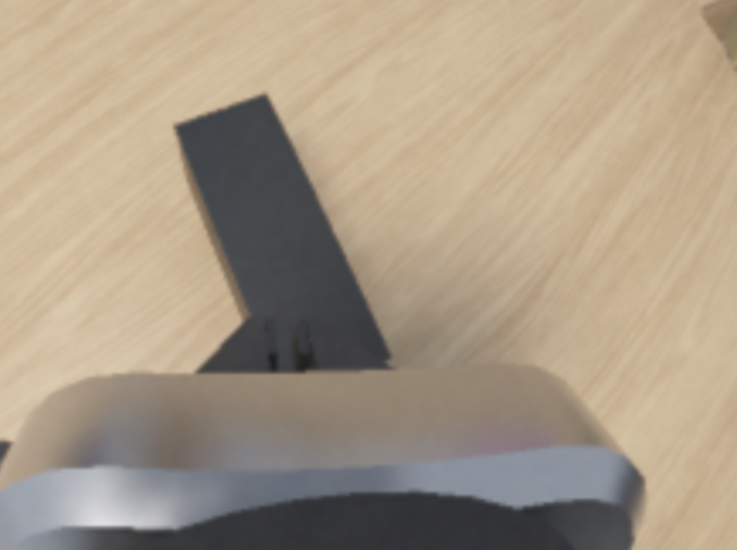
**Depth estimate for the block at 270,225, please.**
Approximately 0.206 metres.

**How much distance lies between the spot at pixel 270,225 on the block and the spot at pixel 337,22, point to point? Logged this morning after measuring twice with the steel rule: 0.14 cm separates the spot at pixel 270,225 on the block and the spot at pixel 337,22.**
I think there's been a mix-up: it looks like 0.143 metres, not 0.14 cm.

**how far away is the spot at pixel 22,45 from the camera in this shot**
The camera is 0.261 metres from the spot at pixel 22,45.

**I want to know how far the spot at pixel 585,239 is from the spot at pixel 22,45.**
Somewhere around 0.296 metres.

